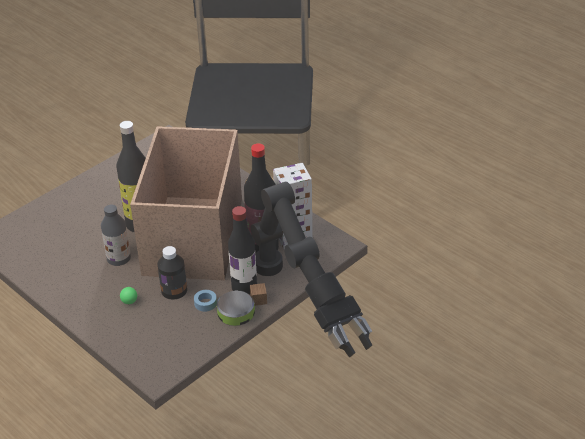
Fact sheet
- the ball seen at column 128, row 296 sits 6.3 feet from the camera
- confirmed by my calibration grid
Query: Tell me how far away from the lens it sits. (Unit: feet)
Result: 6.3 feet
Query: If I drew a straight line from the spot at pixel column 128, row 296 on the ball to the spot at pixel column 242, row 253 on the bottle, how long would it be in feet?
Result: approx. 0.7 feet
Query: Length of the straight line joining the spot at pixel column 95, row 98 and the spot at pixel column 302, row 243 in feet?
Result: approx. 6.9 feet
